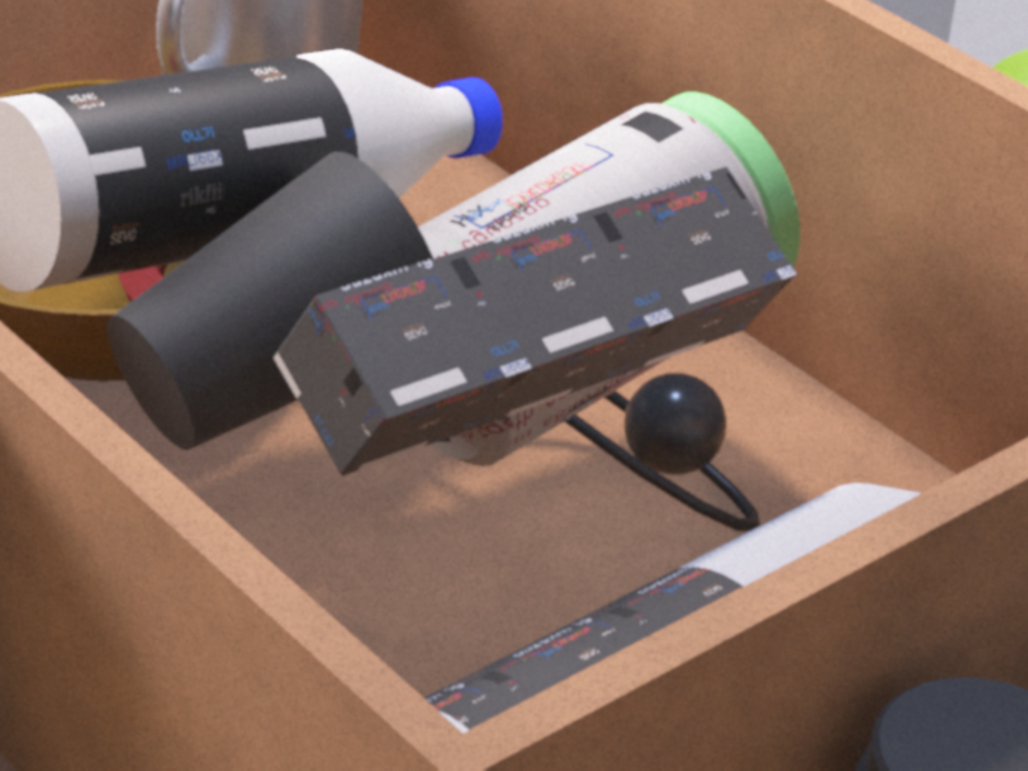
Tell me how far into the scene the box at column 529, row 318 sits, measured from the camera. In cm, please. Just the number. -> 88.1
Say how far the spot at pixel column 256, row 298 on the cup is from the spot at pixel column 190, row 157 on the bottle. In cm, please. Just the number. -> 6.7
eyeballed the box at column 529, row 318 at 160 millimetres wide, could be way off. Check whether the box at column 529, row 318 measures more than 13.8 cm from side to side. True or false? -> false
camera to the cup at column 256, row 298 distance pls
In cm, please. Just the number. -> 90.3
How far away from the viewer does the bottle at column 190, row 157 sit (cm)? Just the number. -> 94
